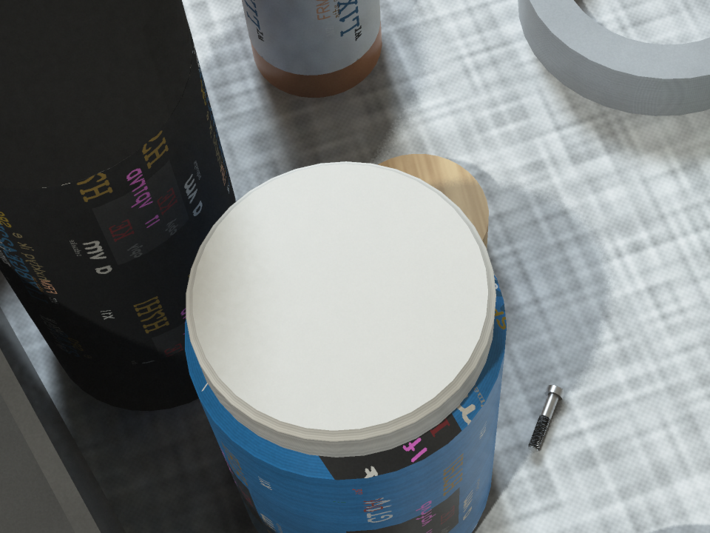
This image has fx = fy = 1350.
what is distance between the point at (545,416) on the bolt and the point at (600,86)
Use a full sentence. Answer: The segment joining the point at (545,416) on the bolt and the point at (600,86) has a length of 13.1 centimeters.
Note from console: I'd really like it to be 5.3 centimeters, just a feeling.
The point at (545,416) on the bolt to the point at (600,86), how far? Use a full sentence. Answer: The direct distance between the point at (545,416) on the bolt and the point at (600,86) works out to 13.1 centimeters.
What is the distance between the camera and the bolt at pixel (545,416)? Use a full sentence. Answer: The camera sees the bolt at pixel (545,416) at a depth of 45 centimeters.
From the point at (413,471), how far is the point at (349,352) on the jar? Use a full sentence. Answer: The Euclidean distance from the point at (349,352) on the jar to the point at (413,471) measures 3.6 centimeters.
